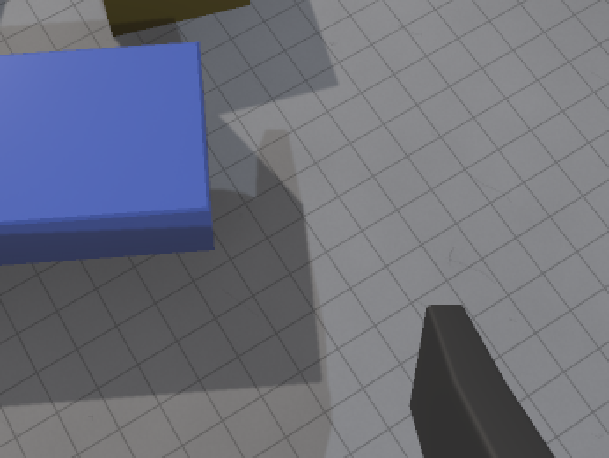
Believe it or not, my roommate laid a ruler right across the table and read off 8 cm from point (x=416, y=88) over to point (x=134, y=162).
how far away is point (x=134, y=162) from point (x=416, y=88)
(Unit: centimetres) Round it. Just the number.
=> 8
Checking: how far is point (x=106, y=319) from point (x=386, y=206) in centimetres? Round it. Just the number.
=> 7
